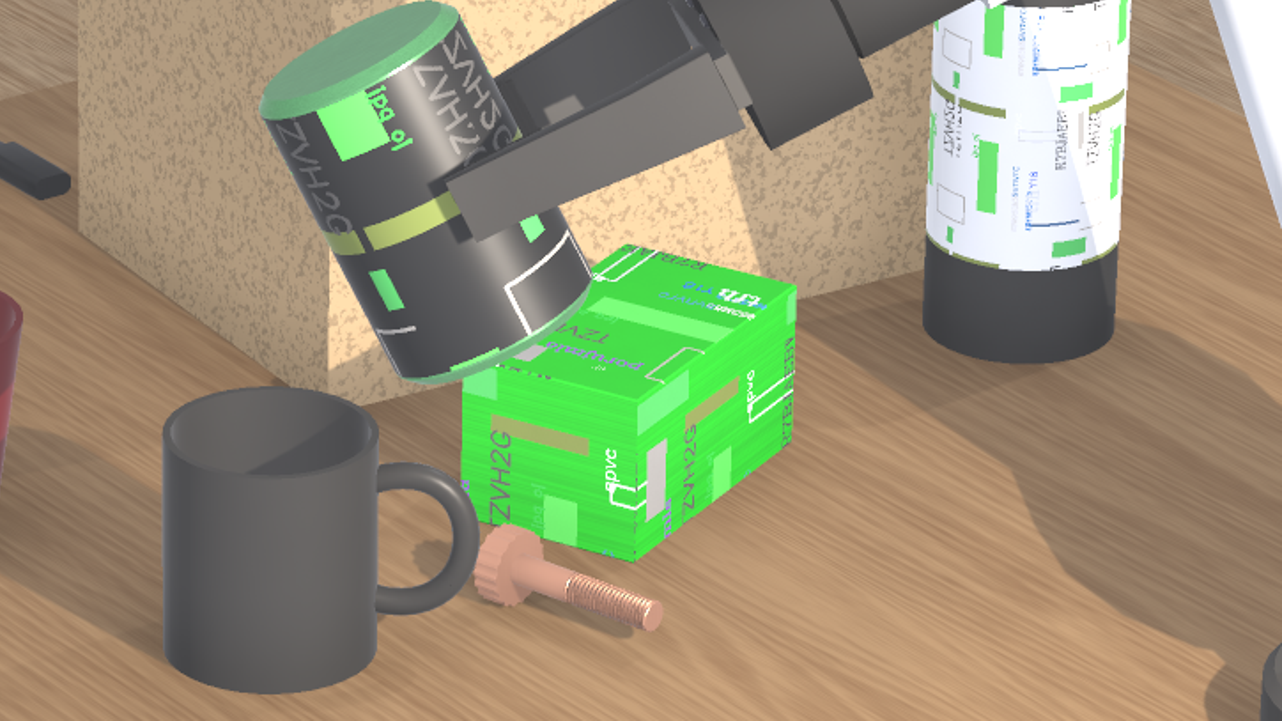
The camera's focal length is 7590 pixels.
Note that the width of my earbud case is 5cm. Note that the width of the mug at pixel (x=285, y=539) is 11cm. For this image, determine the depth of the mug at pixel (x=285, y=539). approximately 262cm
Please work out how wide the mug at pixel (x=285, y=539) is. 11cm
